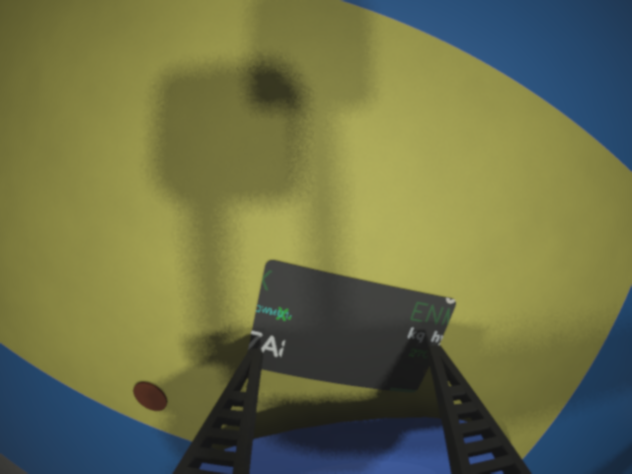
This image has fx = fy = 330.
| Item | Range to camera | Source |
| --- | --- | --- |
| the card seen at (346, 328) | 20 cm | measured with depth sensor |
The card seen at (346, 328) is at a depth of 20 cm.
